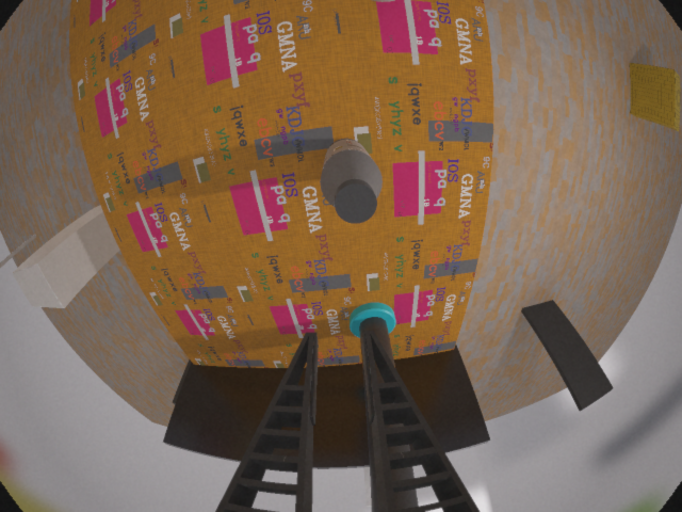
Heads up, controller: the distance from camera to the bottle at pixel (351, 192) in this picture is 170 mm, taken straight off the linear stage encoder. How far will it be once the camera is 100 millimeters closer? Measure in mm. 70 millimeters
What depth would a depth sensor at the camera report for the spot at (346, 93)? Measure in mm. 278 millimeters
